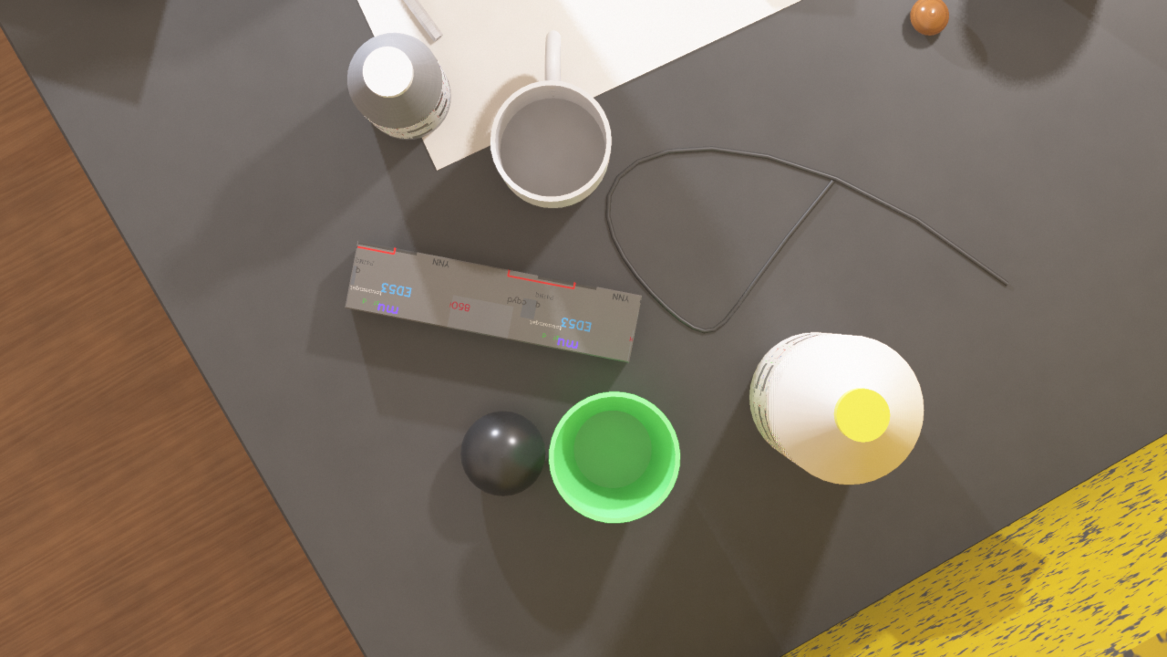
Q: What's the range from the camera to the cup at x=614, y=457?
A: Looks like 1.77 m.
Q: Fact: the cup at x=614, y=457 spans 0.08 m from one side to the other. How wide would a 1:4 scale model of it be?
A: That would be 0.02 m.
